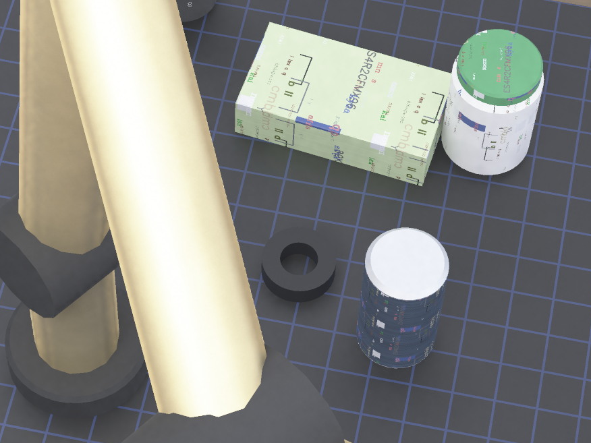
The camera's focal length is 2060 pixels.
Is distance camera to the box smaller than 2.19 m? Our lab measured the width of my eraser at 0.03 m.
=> yes
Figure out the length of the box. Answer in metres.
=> The span of the box along its longest direction is 0.17 m.
